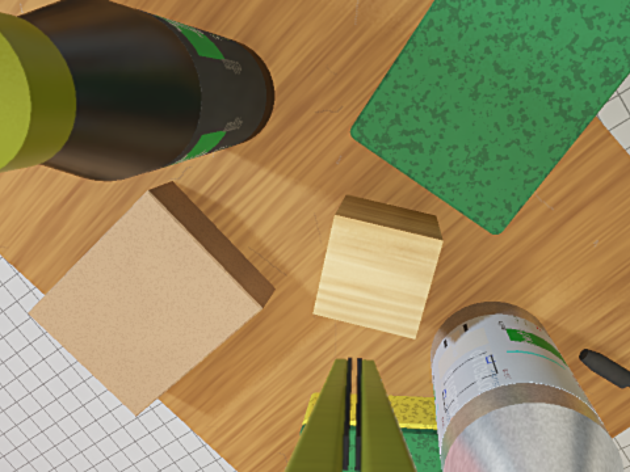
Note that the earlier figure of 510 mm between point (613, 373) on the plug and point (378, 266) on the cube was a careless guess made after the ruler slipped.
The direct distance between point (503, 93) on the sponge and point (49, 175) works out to 210 mm.
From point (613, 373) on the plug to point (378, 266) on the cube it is 125 mm.
